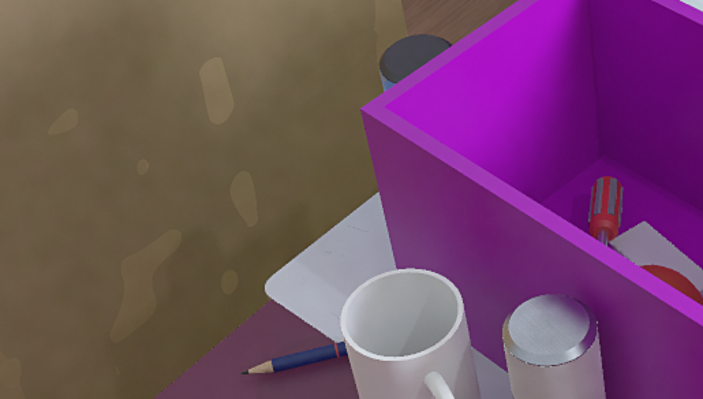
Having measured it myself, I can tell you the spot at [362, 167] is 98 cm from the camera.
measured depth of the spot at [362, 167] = 98 cm
